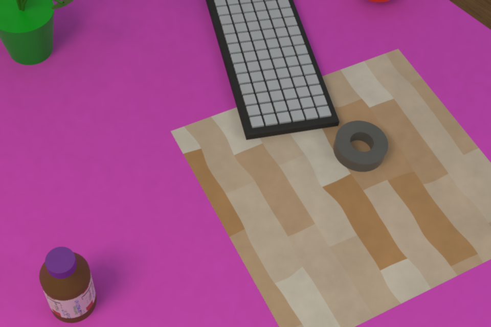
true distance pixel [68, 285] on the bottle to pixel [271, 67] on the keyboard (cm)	43.8
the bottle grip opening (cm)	5
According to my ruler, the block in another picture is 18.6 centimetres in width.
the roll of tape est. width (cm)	6.9
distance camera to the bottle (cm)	73.7
